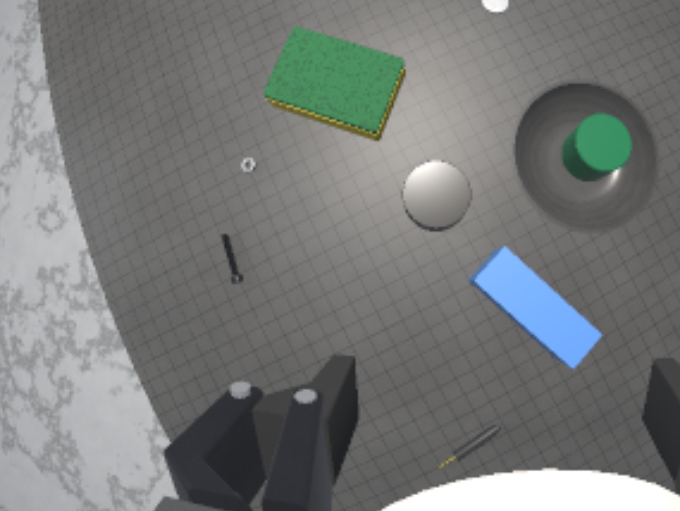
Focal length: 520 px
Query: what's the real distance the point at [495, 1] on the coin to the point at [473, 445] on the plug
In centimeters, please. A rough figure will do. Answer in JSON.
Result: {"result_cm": 34}
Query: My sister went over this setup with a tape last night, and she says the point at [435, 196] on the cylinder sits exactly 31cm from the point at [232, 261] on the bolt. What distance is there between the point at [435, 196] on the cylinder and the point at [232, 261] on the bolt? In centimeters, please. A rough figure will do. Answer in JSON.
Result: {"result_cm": 31}
